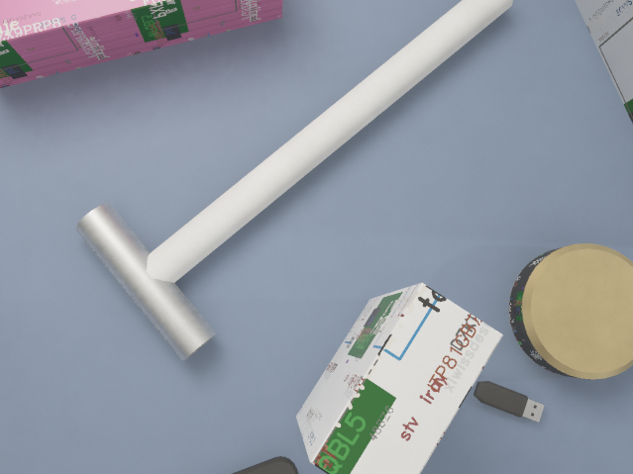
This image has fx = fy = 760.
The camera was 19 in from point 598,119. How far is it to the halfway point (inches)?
9.5 in
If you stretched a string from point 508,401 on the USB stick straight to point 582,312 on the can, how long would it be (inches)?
2.7 in
